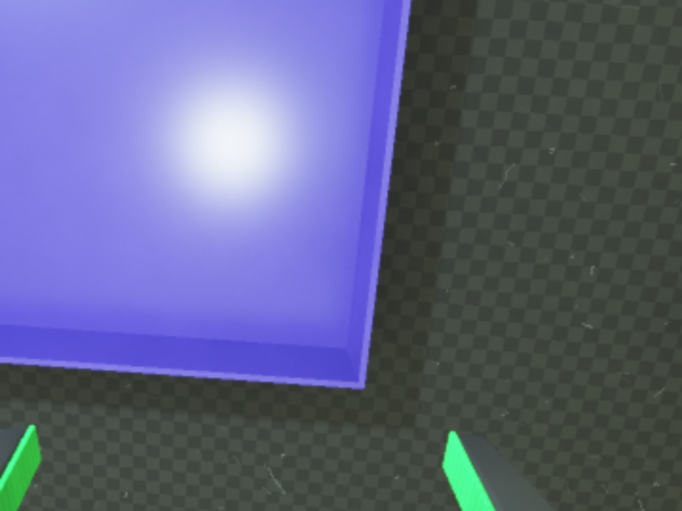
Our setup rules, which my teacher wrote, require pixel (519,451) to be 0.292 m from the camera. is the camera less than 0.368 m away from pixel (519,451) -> no
